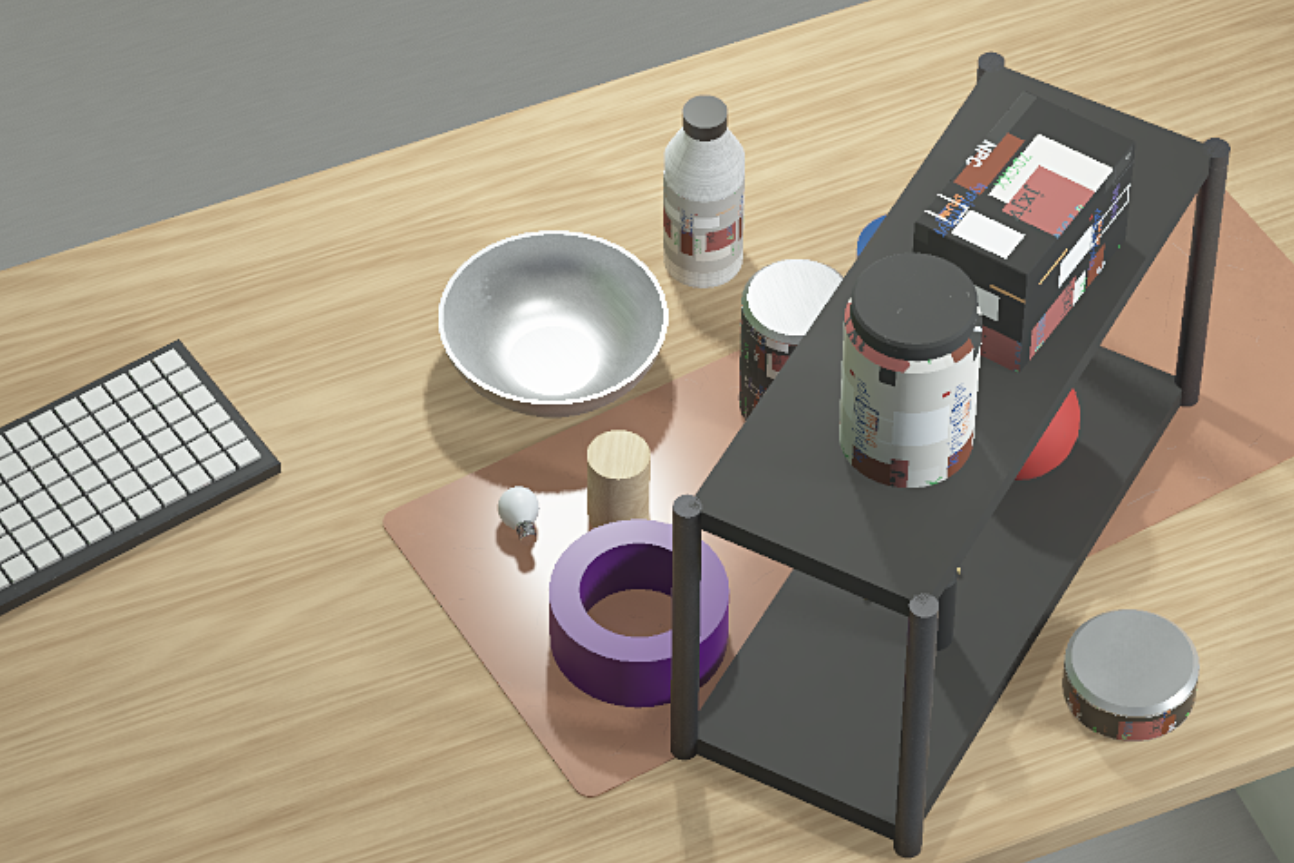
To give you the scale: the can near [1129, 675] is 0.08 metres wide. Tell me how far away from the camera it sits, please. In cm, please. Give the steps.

Physical size = 8.0 cm, as given
Edge pixels: (1062, 675), (1197, 675)
Size in the image = 1197 - 1062 = 135 px
Focal length: about 5340 px
Distance = focal length * physical size / size in the image = 5340 * 8.0 / 135 = 316.4 cm
